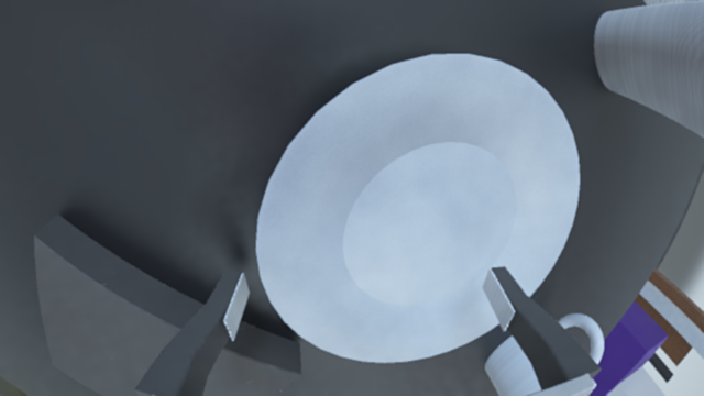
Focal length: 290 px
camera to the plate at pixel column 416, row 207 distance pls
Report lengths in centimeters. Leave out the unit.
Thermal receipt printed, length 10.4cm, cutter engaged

12.3

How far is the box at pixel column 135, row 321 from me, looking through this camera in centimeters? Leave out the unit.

10.5

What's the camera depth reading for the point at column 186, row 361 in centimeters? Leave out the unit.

7.3

